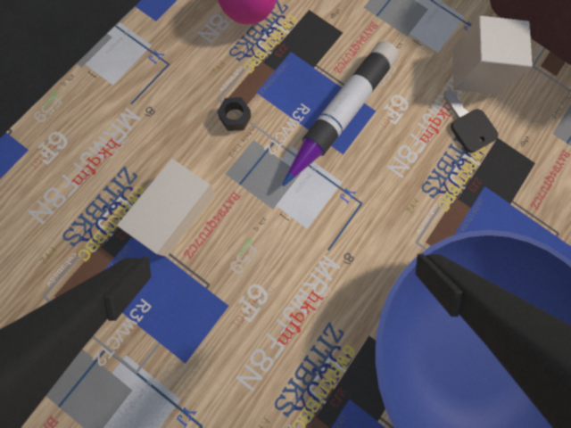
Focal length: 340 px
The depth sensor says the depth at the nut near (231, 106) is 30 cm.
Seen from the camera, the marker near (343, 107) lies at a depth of 28.7 cm.
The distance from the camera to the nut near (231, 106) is 30 cm.
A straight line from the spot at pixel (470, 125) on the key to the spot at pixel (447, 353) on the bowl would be 19.8 cm long.
